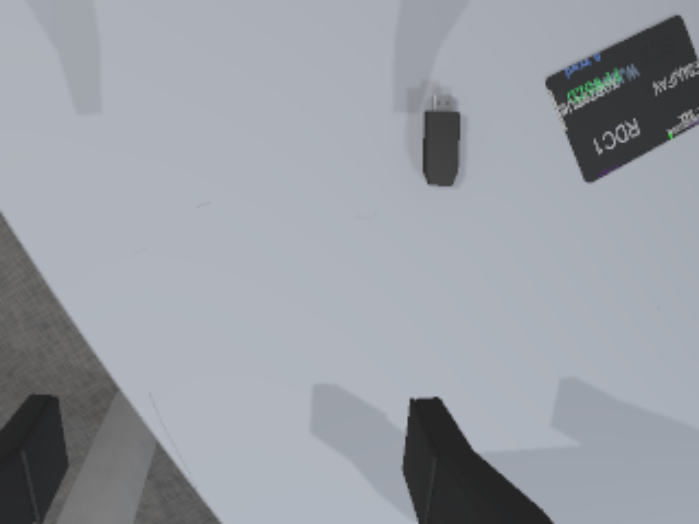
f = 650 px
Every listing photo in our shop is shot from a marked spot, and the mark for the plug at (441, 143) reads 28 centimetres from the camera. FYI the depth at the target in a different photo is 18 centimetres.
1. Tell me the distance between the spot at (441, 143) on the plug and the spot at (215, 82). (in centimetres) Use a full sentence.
A straight line from the spot at (441, 143) on the plug to the spot at (215, 82) would be 10 centimetres long.
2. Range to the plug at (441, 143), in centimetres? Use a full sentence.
The plug at (441, 143) is at a depth of 28 centimetres.
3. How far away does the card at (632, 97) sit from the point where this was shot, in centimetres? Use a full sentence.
The card at (632, 97) has a depth from the camera of 29 centimetres.
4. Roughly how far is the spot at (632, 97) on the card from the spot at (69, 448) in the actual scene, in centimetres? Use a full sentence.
The 3D distance between the spot at (632, 97) on the card and the spot at (69, 448) comes to 107 centimetres.
